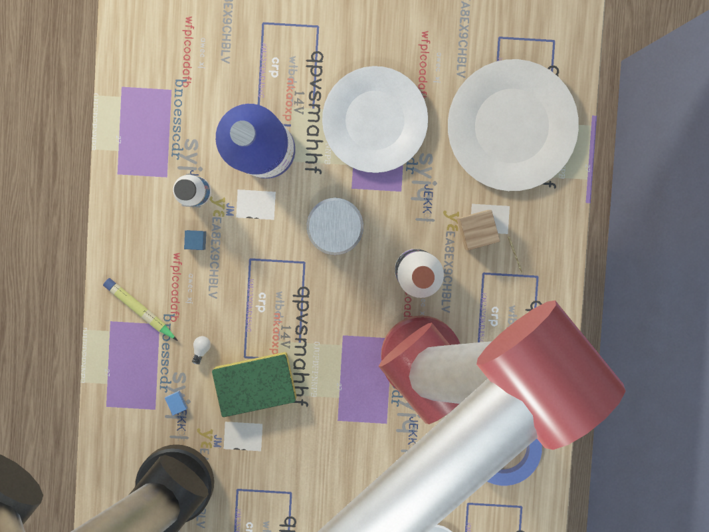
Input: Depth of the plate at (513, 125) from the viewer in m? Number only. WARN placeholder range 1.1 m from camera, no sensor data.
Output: 1.51
